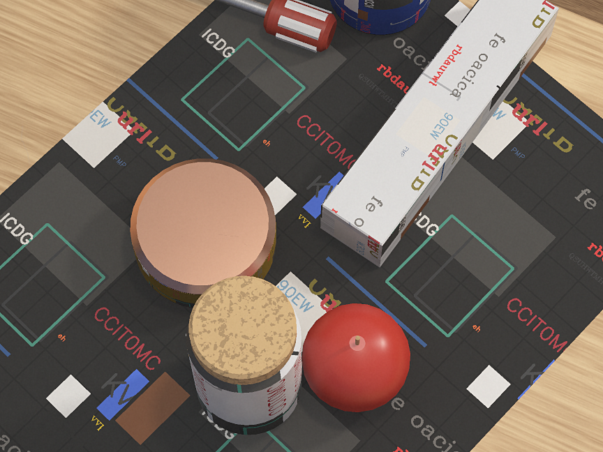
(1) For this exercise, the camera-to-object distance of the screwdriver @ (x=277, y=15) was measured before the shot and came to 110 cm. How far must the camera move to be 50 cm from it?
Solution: That comes to 60 cm.
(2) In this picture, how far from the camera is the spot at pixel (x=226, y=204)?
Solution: The distance between the lens and the spot at pixel (x=226, y=204) is 104.3 cm.
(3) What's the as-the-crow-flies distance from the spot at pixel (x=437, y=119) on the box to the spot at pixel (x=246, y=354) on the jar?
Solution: The Euclidean distance from the spot at pixel (x=437, y=119) on the box to the spot at pixel (x=246, y=354) on the jar measures 22.1 cm.
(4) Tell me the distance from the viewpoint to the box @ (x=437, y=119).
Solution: The distance from the camera to the box @ (x=437, y=119) is 105.7 cm.
